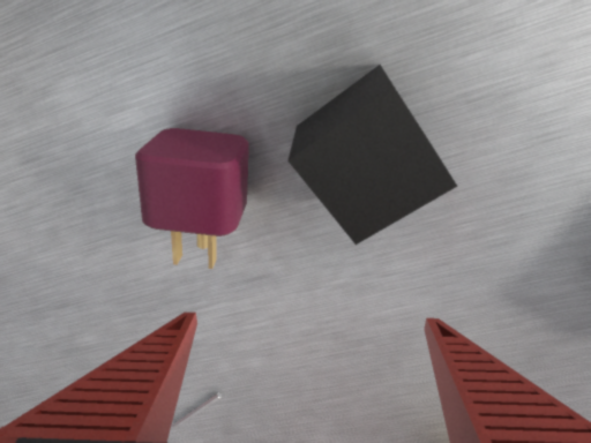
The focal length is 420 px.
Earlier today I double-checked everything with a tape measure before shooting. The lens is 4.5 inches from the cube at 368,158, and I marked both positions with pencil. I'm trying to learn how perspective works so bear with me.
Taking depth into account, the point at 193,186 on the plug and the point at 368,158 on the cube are 2.1 inches apart.
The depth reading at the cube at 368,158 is 4.5 inches.
